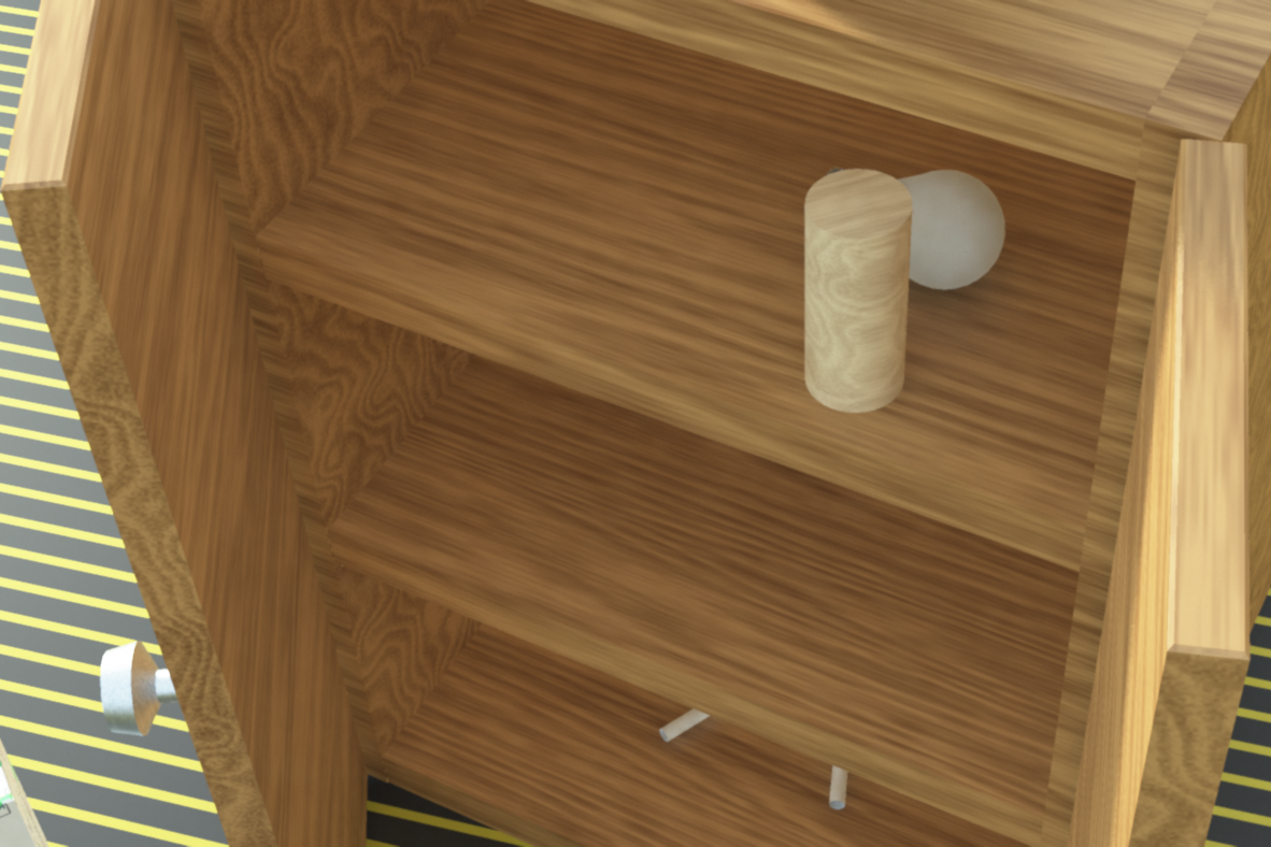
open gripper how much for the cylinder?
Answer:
1.1 inches
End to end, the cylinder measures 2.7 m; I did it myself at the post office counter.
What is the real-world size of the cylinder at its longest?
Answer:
I think there's been a mix-up: it looks like 2.7 inches, not 2.7 m.
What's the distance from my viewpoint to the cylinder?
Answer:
22.2 inches
